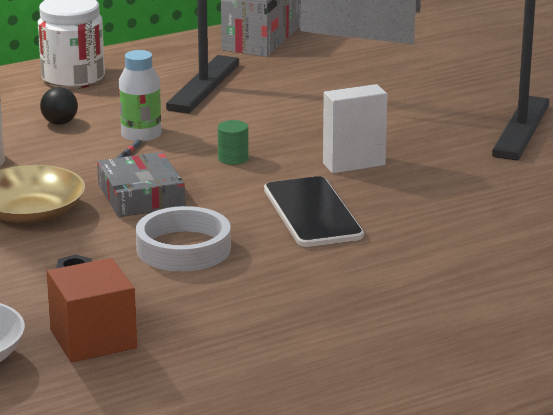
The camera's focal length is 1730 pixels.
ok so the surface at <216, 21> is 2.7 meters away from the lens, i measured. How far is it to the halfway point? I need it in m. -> 1.35 m
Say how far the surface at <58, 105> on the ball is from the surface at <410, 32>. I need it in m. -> Roughly 0.41 m
